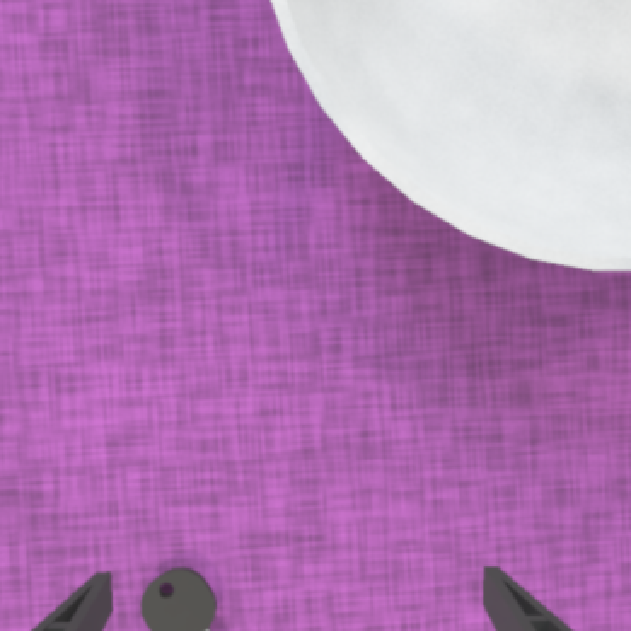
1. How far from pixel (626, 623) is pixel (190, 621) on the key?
118 mm.
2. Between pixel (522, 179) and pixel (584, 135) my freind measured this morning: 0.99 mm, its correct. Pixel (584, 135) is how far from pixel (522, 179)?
0.99 mm can't be right. It looks like about 25 mm.
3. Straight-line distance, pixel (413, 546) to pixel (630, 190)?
108 mm.
